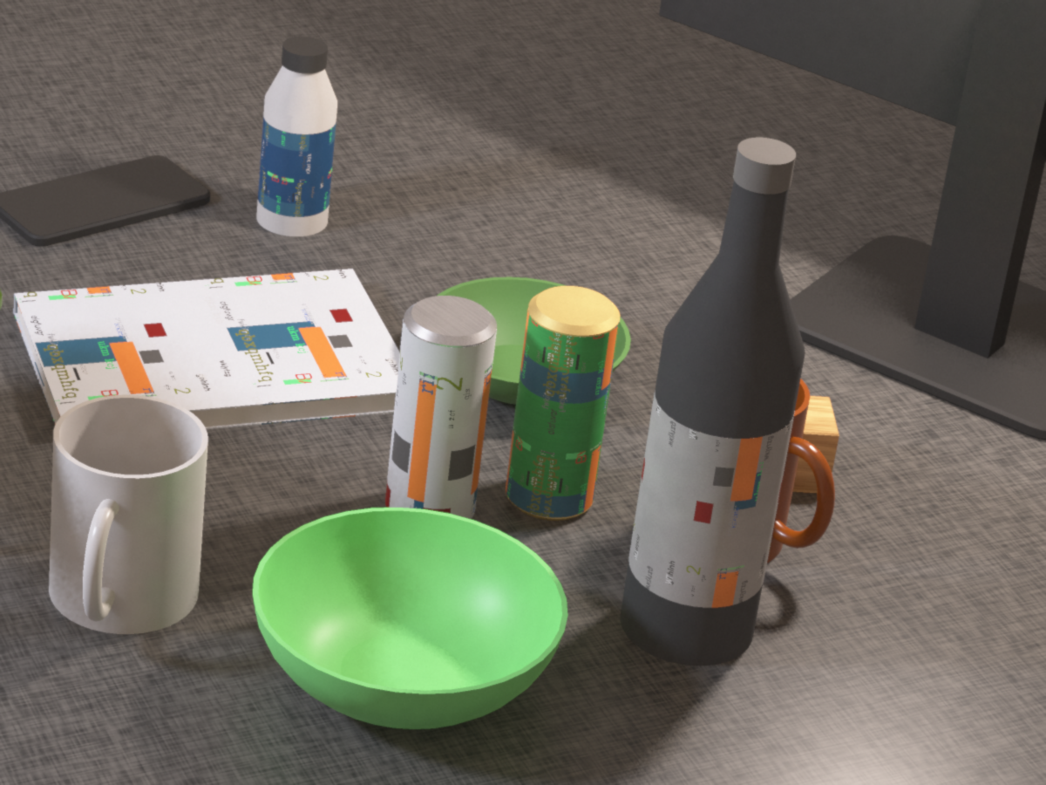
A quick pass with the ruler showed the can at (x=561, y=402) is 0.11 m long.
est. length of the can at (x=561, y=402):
0.11 m.
